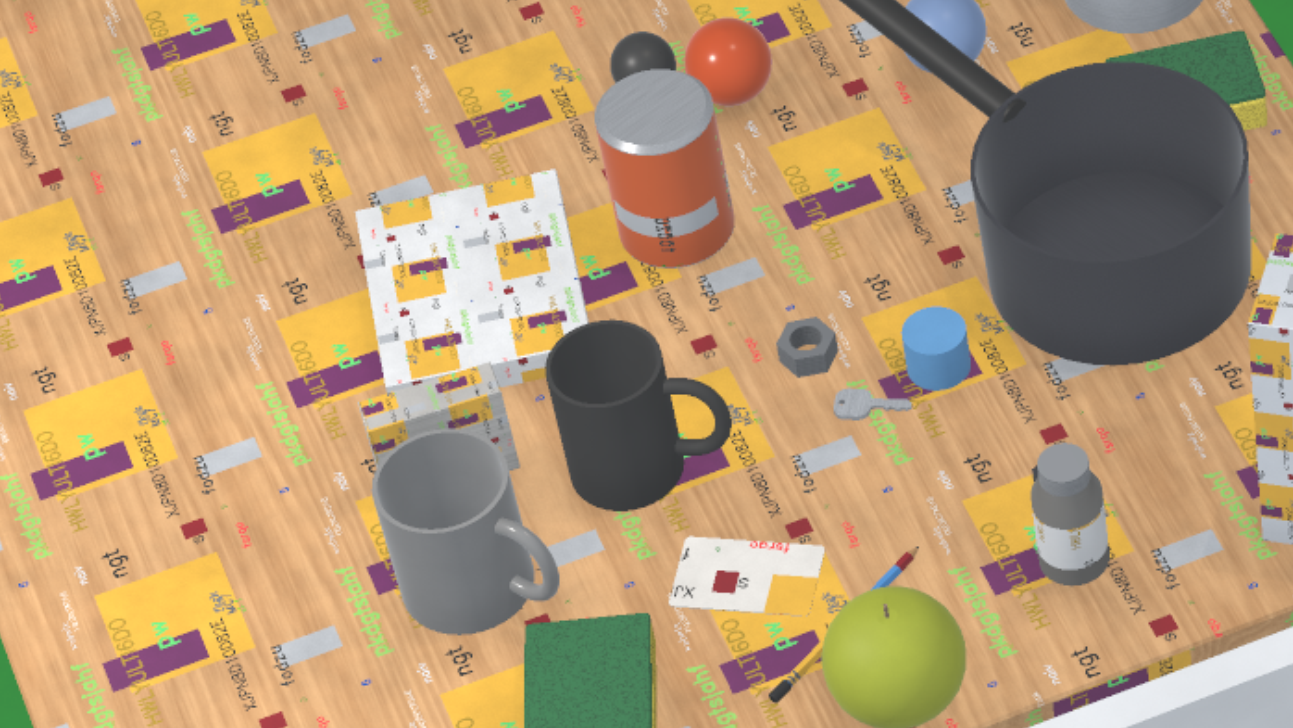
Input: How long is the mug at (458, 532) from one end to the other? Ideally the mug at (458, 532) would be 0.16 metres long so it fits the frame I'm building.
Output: 0.12 metres
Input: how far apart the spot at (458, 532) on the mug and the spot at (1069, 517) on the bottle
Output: 0.35 metres
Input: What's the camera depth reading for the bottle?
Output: 2.79 metres
